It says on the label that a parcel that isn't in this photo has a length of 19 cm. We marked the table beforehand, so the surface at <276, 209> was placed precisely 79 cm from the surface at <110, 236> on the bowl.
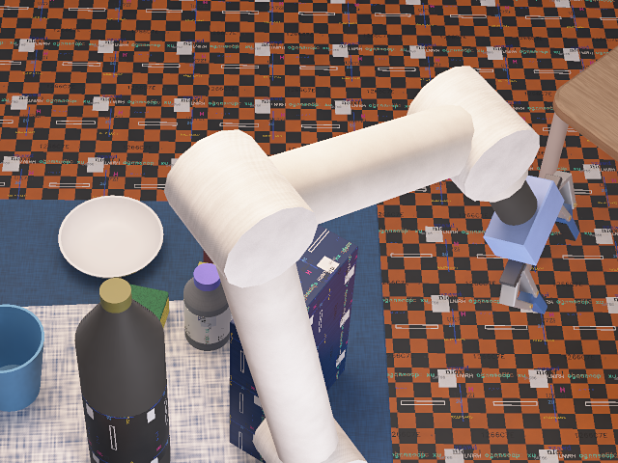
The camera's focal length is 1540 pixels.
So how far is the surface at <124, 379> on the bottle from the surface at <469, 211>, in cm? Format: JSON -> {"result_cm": 158}
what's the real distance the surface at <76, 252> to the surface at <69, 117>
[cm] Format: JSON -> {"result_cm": 128}
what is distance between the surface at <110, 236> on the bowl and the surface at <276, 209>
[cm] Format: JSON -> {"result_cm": 79}
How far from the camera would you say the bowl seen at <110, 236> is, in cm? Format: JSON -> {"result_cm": 188}
